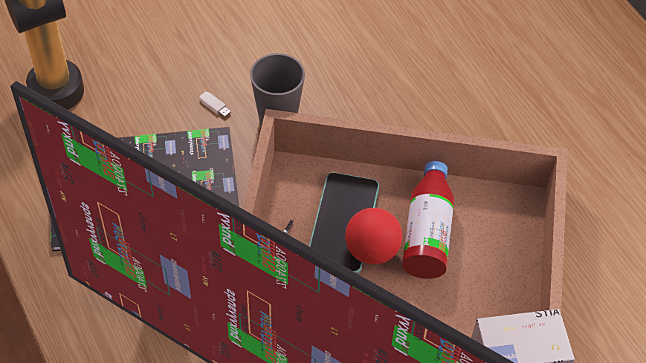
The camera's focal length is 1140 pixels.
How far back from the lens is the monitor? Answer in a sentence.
Its depth is about 109.9 cm.
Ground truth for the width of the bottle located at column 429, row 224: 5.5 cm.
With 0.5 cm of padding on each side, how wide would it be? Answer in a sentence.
That comes to 6.5 cm.
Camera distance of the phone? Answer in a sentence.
That's 151.2 cm.
